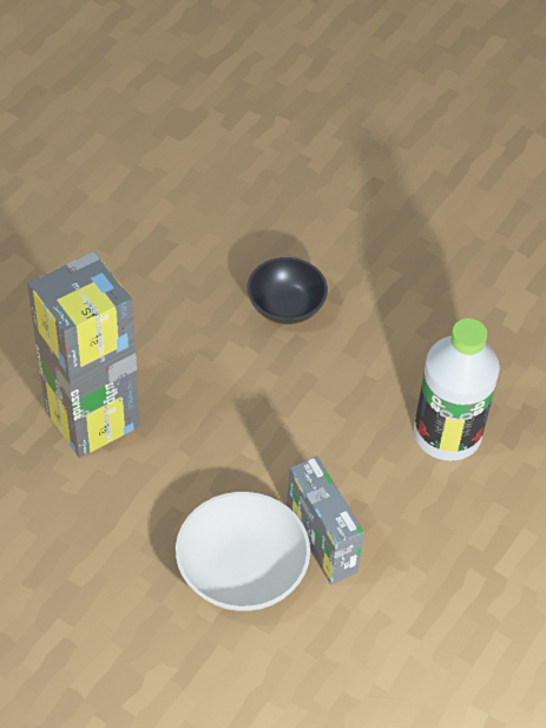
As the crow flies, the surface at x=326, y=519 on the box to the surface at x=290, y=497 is 0.07 m.
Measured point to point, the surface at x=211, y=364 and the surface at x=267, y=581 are 0.24 m apart.
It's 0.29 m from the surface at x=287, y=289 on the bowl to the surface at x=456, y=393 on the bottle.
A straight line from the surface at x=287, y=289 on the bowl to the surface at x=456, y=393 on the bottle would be 0.29 m long.
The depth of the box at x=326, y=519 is 1.51 m.
